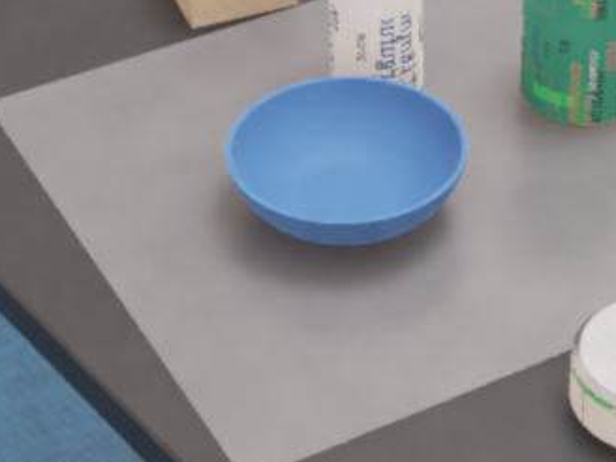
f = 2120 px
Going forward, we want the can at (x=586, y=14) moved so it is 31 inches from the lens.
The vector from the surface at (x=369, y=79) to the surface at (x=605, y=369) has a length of 10.2 inches.
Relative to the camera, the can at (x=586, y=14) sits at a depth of 45.7 inches.
